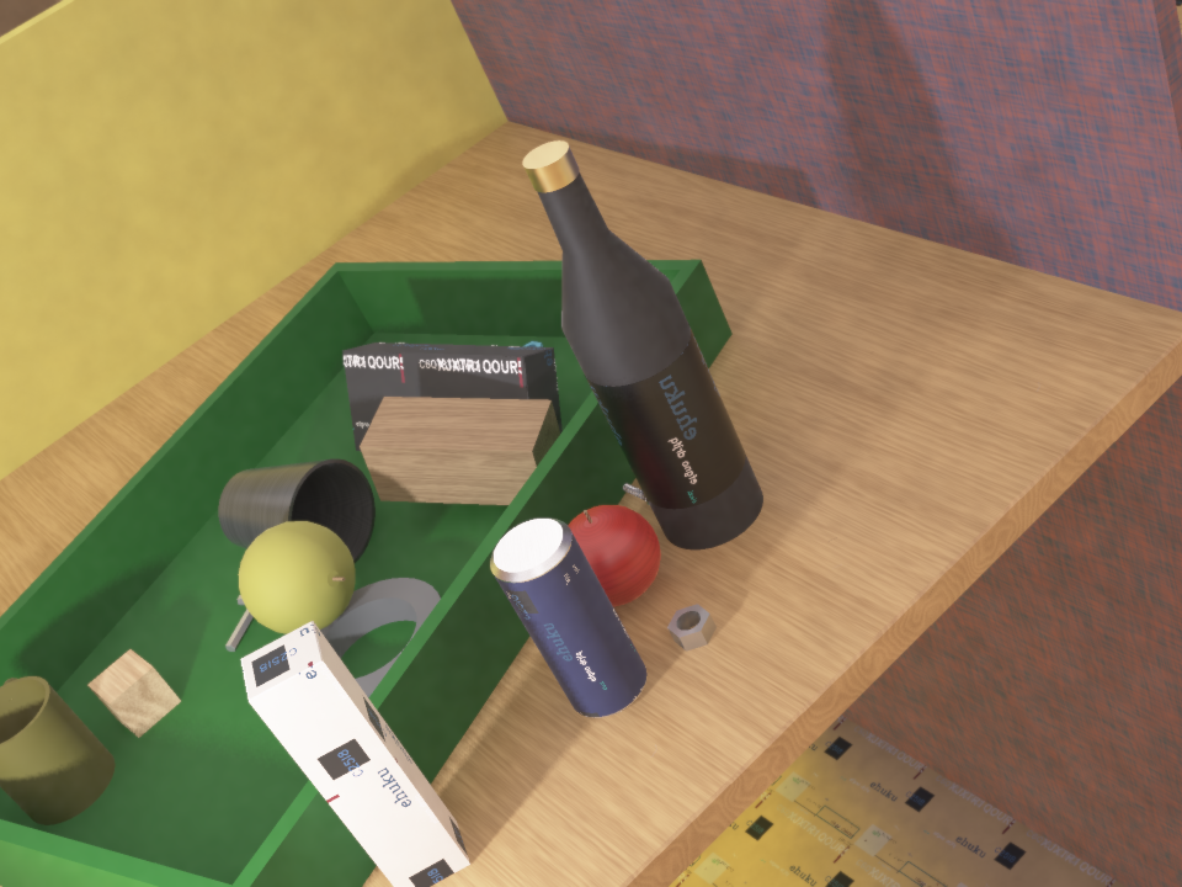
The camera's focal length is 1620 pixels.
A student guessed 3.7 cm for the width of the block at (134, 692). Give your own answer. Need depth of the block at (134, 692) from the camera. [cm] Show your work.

Physical size ≈ 5.1 cm
Opposite edges: (111, 666), (158, 720)
Apparent size = √((158 - 111)² + (720 - 666)²) = 72 px
Distance from the camera = focal length × physical size / apparent size = 1620 × 5.1 / 72 = 114.8 cm
